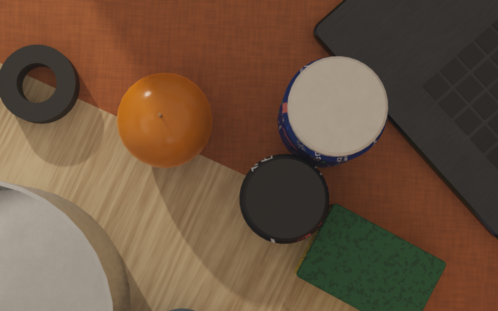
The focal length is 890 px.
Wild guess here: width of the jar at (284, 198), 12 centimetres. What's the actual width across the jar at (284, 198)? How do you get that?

Distance from the camera ~ 63.4 cm
Edge pixels: (239, 198), (328, 198)
Size in the image = 328 - 239 = 89 px
Real size = distance from the camera * size in the image / focal length = 63.4 * 89 / 890 = 6.3 cm
